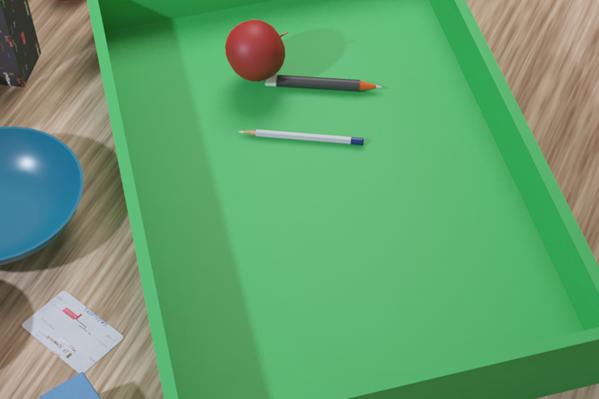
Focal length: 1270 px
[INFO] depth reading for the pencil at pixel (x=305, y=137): 134.5 cm.
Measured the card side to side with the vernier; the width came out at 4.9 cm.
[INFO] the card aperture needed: 4.9 cm.
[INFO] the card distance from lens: 109.2 cm.
